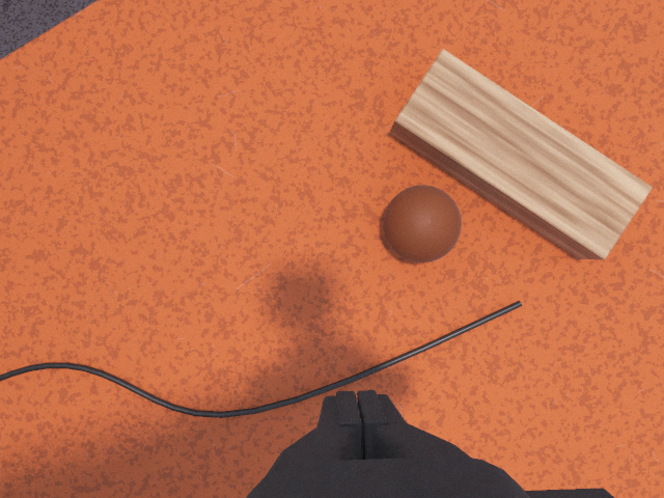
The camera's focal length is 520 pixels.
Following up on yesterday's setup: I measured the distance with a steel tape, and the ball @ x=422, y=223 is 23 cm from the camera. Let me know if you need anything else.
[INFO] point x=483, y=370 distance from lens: 26.6 cm
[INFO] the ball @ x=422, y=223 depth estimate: 23 cm
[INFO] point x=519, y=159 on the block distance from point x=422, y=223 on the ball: 5.6 cm
